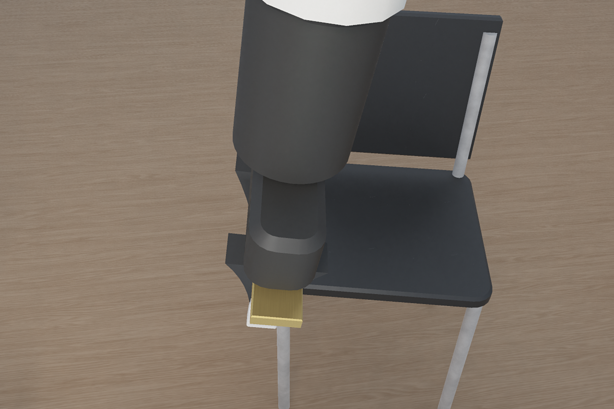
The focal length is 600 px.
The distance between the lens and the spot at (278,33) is 0.188 meters.
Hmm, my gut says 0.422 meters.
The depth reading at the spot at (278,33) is 0.188 meters.
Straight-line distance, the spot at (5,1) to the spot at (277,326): 3.031 meters.
